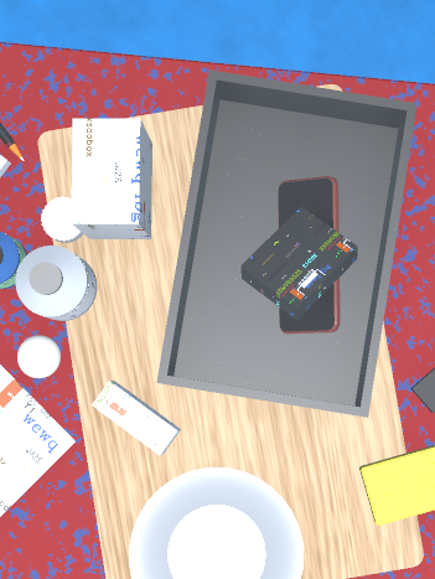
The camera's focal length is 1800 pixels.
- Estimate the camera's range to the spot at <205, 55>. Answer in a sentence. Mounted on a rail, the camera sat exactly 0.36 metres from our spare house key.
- It's 2.76 metres away.
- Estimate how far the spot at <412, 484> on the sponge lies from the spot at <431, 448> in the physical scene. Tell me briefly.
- approx 0.04 metres
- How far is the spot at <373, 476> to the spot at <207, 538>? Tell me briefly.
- 0.18 metres
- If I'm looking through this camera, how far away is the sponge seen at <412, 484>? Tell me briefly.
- Maybe 1.76 metres.
